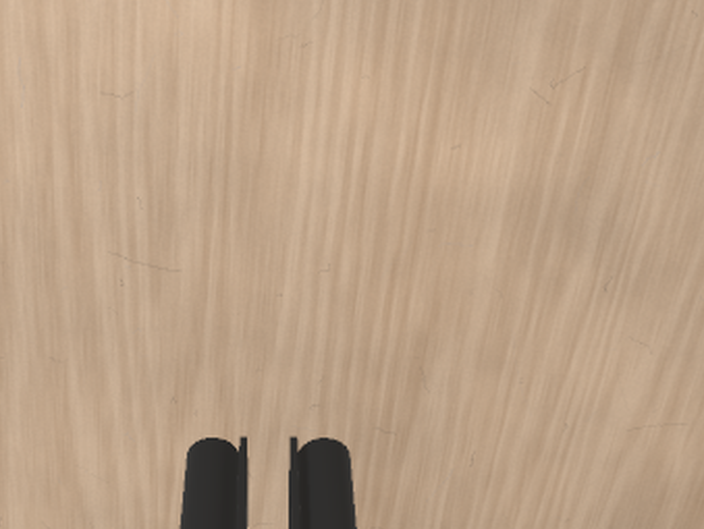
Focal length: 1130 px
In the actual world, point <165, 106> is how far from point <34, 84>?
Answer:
1.3 inches
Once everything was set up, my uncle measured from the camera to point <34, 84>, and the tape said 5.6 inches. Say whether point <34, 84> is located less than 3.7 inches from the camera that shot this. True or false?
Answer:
False
